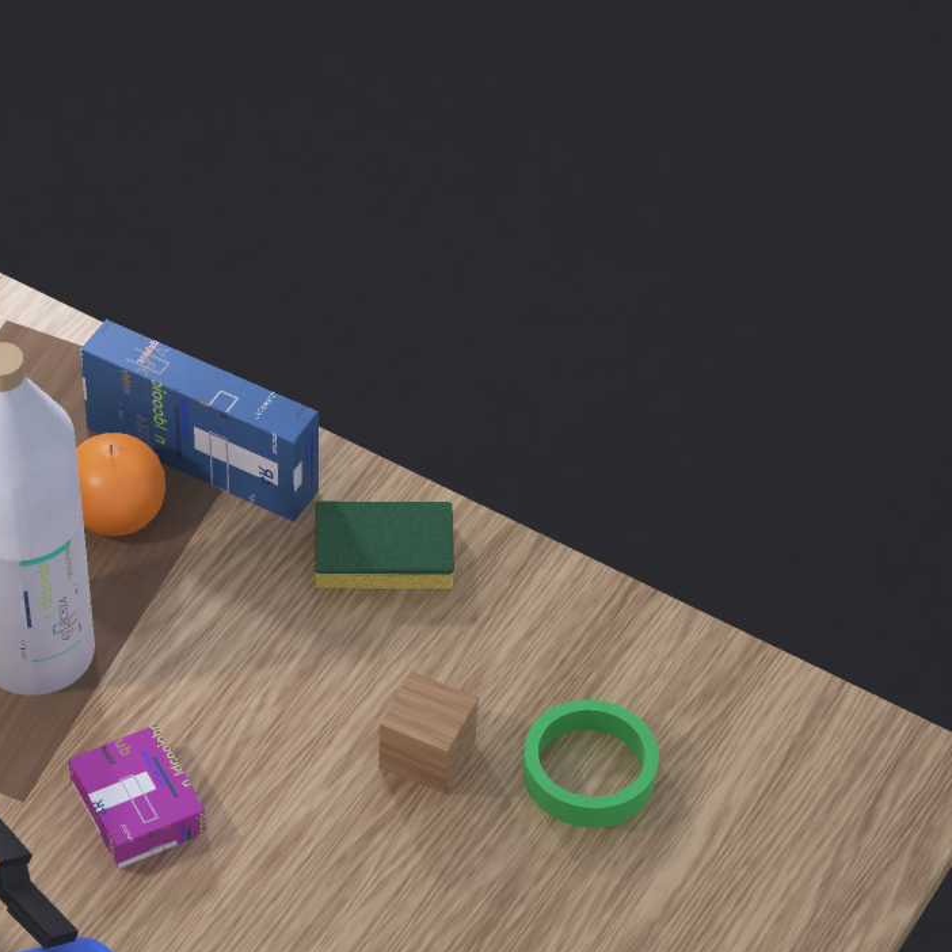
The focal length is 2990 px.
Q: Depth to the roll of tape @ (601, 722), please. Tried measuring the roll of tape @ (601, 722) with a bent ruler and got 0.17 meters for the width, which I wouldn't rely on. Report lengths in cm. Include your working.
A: Real size ≈ 9.4 cm
Endpoints: (524, 753), (655, 772)
Size in the image = √((655 - 524)² + (772 - 753)²) = 132 px
Depth = focal length · real size / size in the image = 2990 · 9.4 / 132 = 212.9 cm
